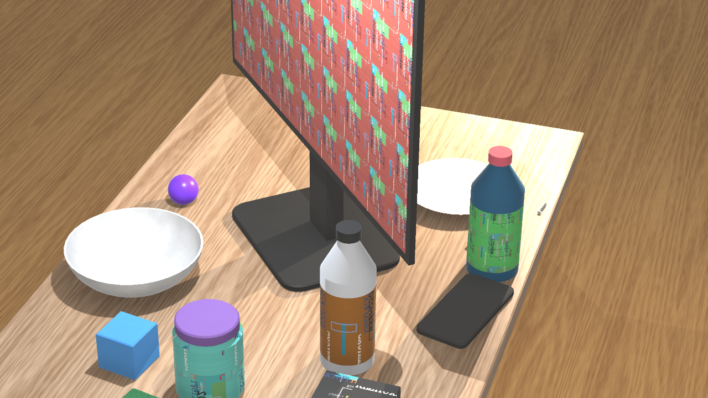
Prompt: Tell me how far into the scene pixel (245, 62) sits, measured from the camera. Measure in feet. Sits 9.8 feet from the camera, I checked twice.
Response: 9.8

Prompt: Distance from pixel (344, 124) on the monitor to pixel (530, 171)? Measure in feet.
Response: 2

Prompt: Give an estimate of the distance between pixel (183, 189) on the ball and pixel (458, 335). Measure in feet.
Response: 2.1

